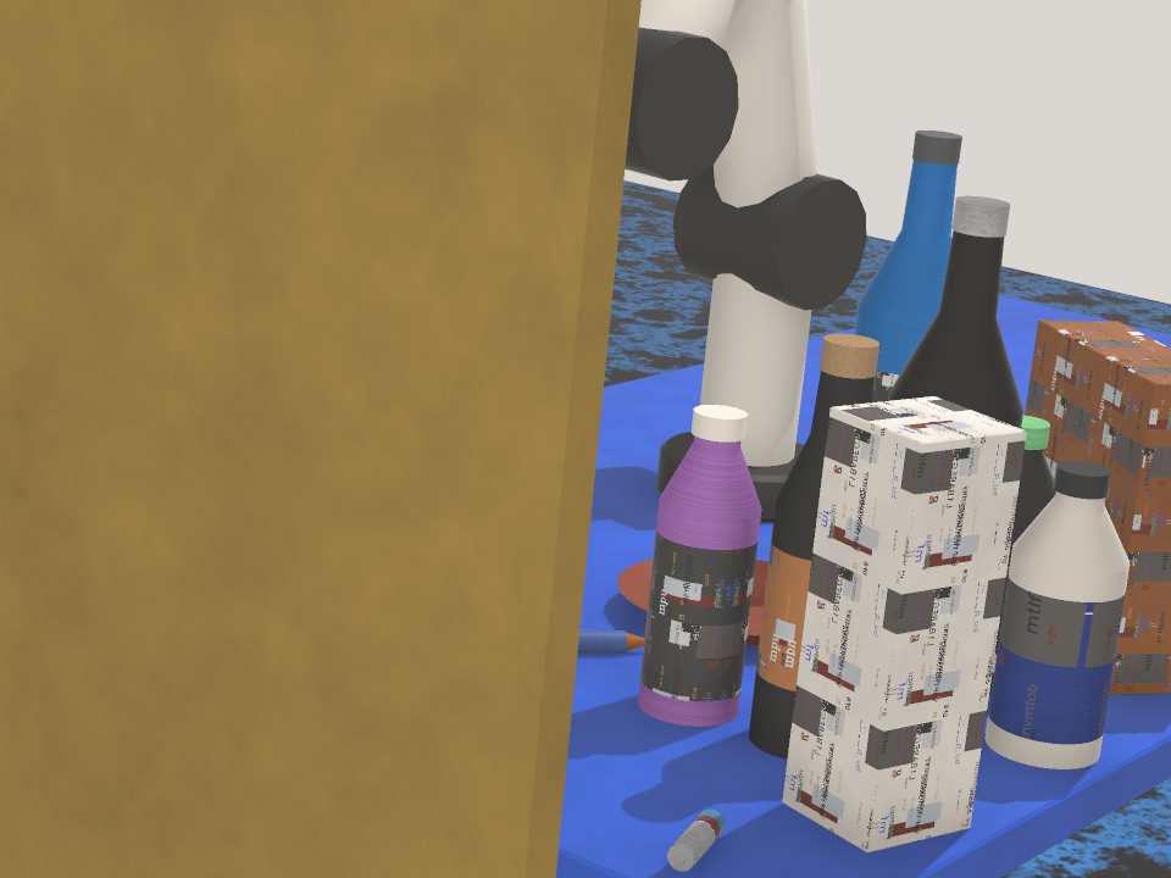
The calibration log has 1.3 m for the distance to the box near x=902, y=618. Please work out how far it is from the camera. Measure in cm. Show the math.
Depth ≈ 130.0 cm, as given
There's nothing to calculate: the depth is 130.0 cm.
